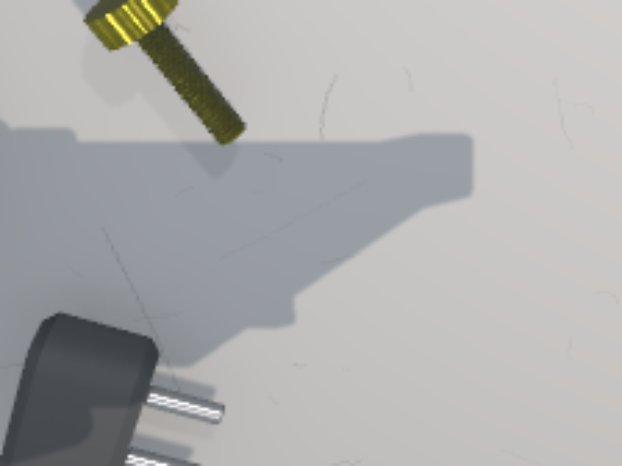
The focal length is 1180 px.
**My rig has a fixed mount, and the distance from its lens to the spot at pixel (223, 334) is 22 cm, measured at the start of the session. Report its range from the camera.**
22 cm

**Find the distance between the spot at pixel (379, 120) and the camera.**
19 cm

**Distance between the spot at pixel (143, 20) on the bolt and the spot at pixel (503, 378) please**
9.5 cm

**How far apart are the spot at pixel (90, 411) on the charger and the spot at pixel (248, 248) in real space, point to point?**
3.9 cm

